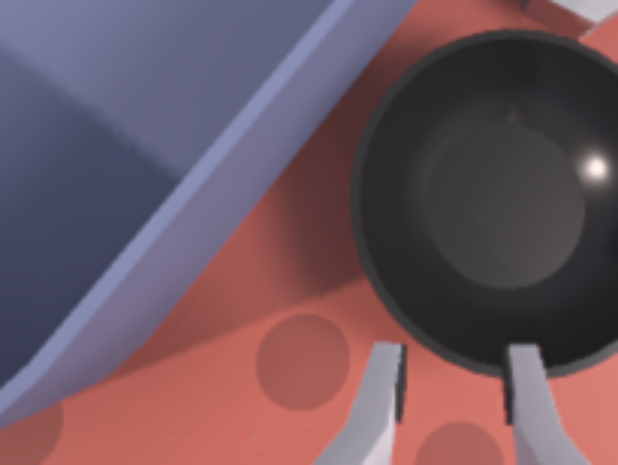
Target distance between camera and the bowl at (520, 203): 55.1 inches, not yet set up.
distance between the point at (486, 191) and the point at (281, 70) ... 3.9 inches.
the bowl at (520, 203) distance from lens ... 9 inches.
